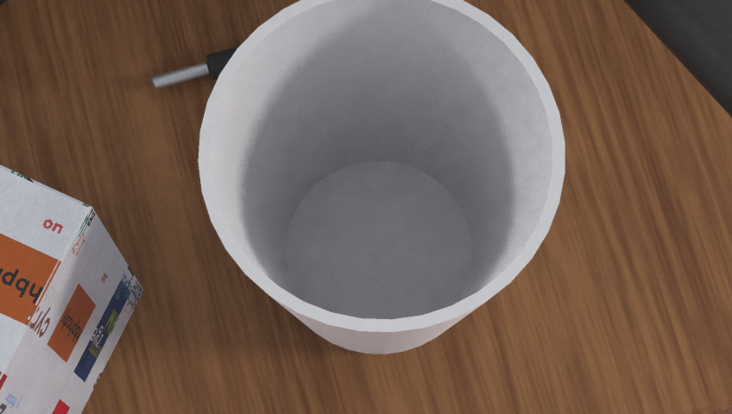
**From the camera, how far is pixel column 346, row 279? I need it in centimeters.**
about 47.1 centimetres

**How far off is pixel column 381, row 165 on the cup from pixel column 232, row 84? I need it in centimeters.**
about 10.1 centimetres

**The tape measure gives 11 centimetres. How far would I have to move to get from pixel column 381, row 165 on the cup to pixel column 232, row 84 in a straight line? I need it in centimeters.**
11 centimetres

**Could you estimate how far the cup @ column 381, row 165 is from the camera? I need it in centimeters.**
about 52.3 centimetres

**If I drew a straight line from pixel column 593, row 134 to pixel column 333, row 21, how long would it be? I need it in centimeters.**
about 12.9 centimetres

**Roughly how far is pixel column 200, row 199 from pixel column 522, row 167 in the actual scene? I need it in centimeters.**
about 12.5 centimetres

